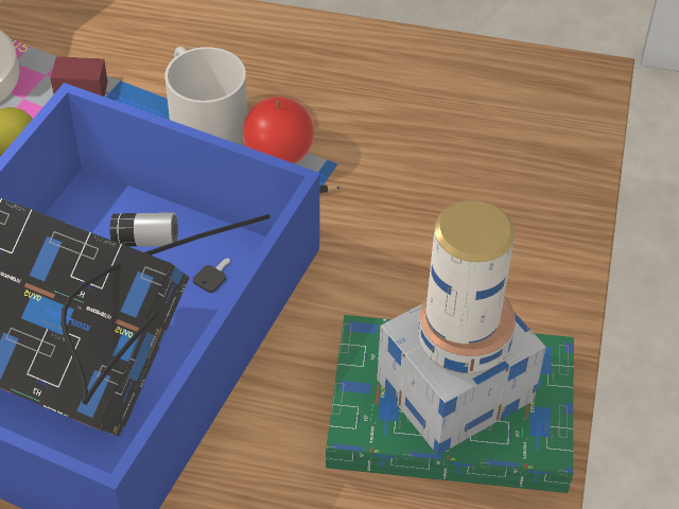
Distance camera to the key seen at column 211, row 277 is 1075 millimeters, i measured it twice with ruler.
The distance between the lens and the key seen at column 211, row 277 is 1075 millimeters.
